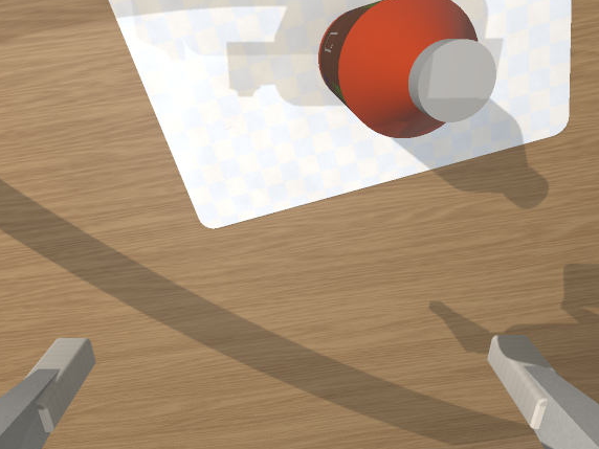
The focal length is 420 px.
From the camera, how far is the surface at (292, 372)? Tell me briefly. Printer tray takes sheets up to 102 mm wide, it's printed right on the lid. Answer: It's 482 mm away.
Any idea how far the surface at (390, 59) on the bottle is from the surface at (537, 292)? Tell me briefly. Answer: Around 369 mm, point to point.
